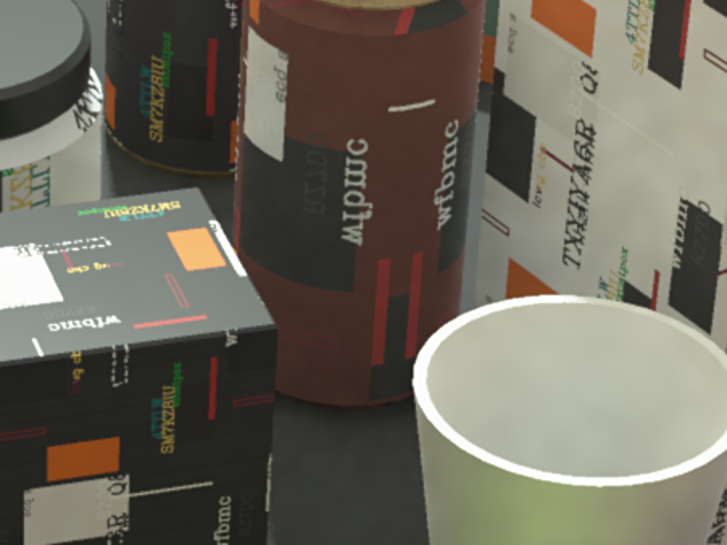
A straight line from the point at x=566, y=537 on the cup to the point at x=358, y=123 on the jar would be 15.3 centimetres long.
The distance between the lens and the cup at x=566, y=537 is 92.2 centimetres.
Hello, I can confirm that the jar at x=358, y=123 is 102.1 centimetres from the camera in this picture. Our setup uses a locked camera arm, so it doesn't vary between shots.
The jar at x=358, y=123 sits 102.1 centimetres from the camera.
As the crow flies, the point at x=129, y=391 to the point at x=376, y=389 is 25.1 centimetres.
